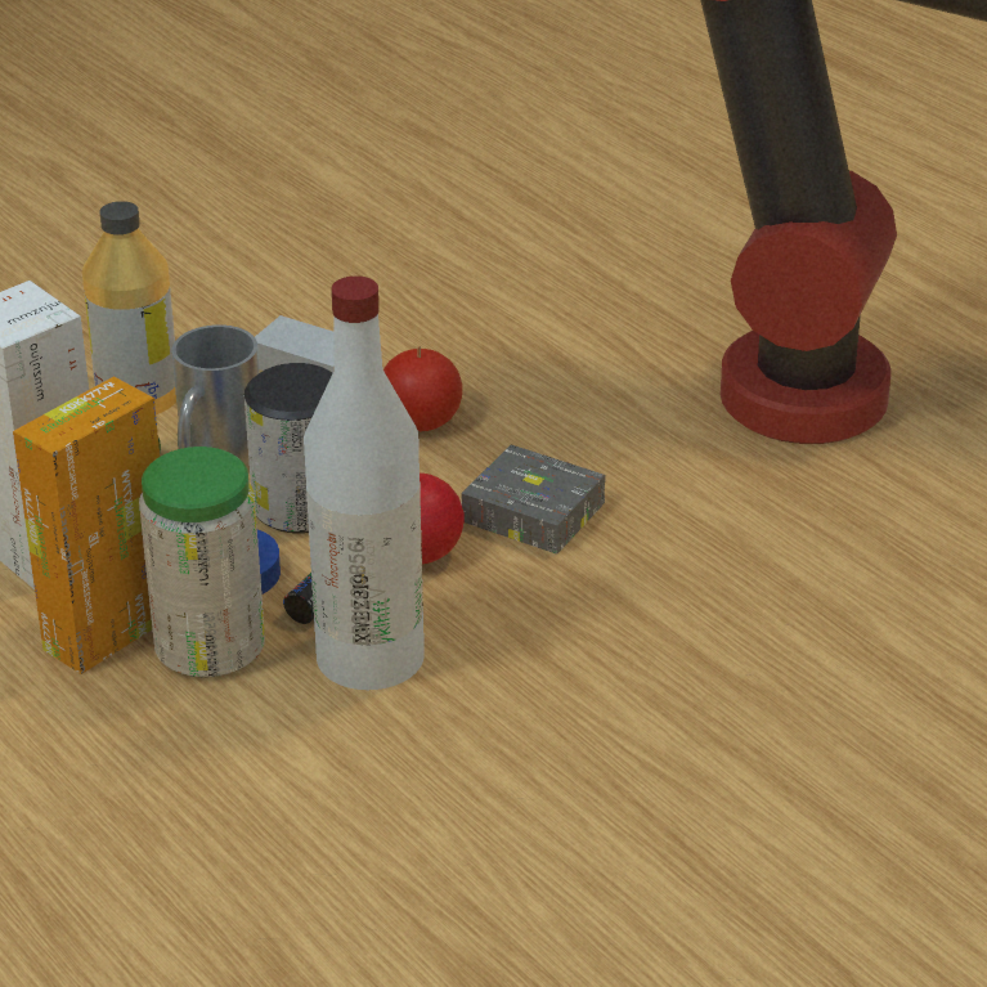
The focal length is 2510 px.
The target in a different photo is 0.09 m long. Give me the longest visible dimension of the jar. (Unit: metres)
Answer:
0.16 m
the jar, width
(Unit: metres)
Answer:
0.08 m
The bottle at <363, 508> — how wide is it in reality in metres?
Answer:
0.07 m
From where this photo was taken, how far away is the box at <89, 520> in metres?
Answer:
1.7 m
